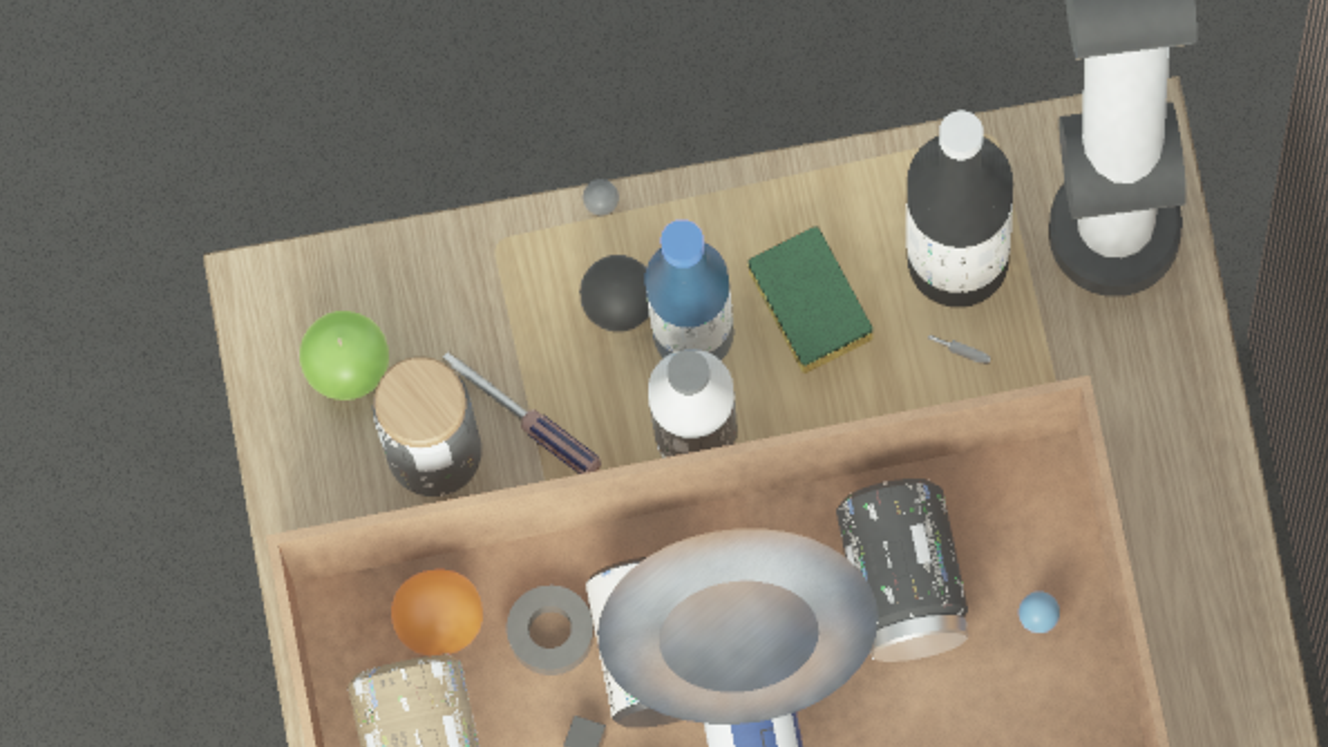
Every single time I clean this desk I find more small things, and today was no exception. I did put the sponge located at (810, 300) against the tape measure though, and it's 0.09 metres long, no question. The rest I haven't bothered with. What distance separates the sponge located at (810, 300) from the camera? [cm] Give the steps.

True span ≈ 9.0 cm (your figure)
Opposite edges: (781, 245), (840, 355)
Span in pixels = √((840 - 781)² + (355 - 245)²) = 125 px
Focal length ≈ 6250 px
Distance = focal length × true span / span in pixels = 6250 × 9.0 / 125 = 450.0 cm
